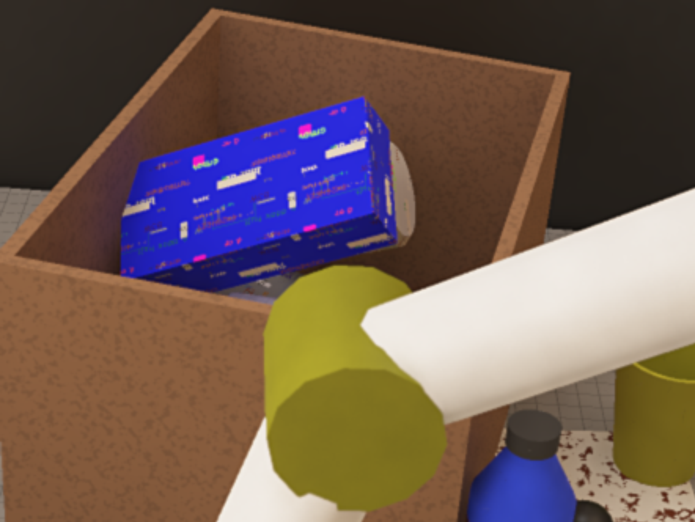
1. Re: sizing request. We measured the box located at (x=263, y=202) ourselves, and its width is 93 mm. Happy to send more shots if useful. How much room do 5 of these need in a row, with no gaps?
465 mm
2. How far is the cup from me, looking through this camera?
1085 mm
